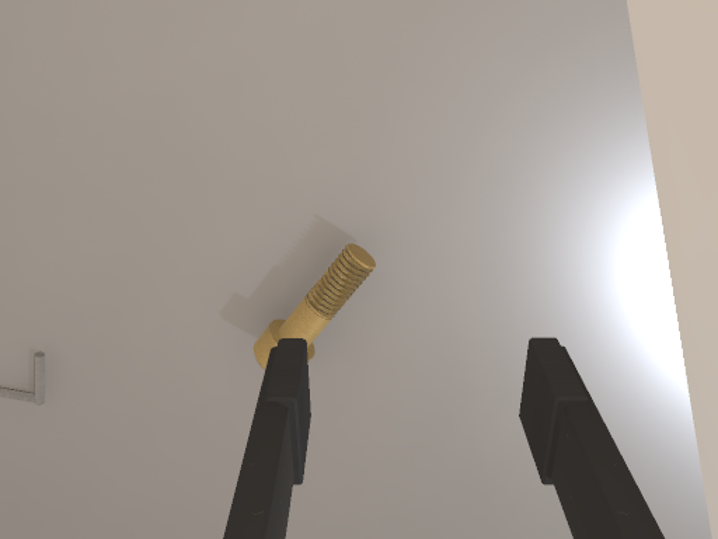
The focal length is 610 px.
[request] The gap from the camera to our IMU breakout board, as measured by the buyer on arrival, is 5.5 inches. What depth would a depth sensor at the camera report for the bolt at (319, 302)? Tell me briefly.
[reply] Depth: 10.4 inches.
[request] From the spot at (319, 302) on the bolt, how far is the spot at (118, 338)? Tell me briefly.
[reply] ~4.1 inches
